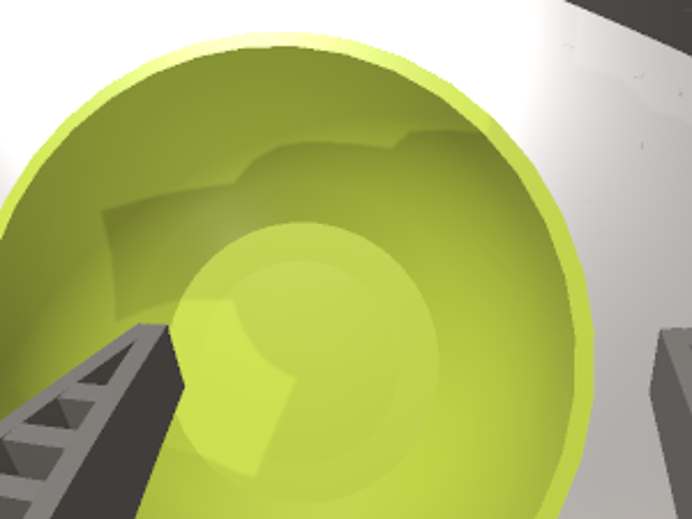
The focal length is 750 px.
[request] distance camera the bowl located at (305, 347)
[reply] 154 millimeters.
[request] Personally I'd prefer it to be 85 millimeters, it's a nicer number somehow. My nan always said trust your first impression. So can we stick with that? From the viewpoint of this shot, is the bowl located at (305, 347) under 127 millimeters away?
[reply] No.
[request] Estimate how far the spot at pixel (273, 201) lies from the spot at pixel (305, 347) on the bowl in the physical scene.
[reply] 31 millimeters.
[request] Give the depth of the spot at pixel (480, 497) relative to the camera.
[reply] 126 millimeters.
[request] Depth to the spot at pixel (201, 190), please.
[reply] 154 millimeters.
